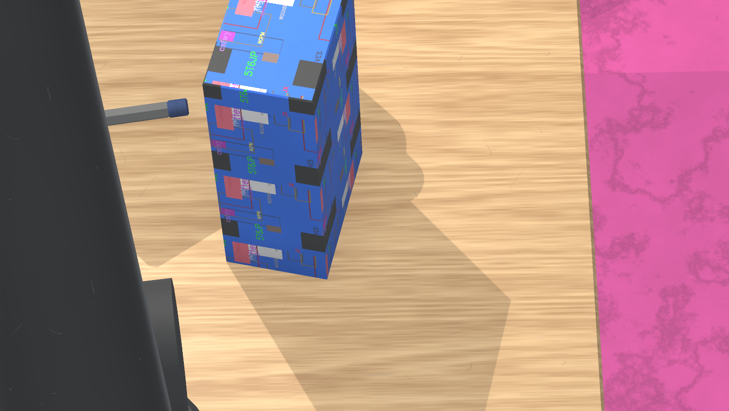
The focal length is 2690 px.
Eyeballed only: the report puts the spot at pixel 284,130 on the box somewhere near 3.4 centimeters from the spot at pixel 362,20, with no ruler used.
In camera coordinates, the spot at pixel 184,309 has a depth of 149.8 centimeters.
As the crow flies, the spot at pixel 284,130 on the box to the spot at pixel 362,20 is 23 centimeters.
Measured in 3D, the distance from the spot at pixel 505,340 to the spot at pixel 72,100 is 63.1 centimeters.
